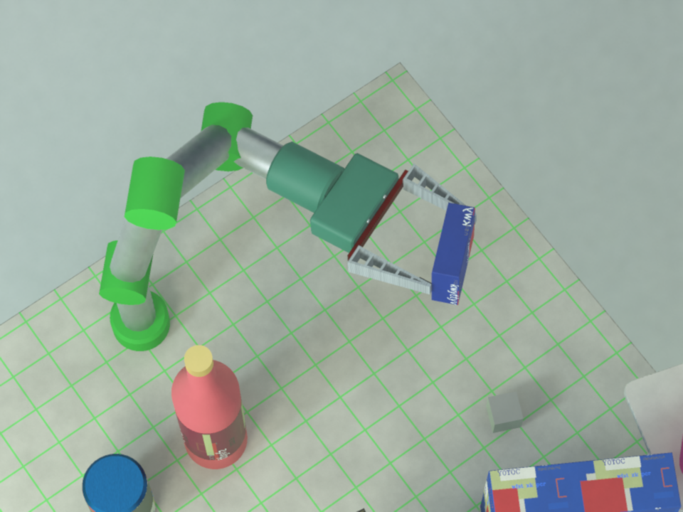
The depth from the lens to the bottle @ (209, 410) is 2.19 m.
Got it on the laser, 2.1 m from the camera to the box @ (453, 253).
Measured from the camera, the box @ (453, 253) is 2.1 m away.
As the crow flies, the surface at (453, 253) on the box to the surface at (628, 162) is 1.44 m.
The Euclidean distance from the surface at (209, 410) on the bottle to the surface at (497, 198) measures 0.53 m.
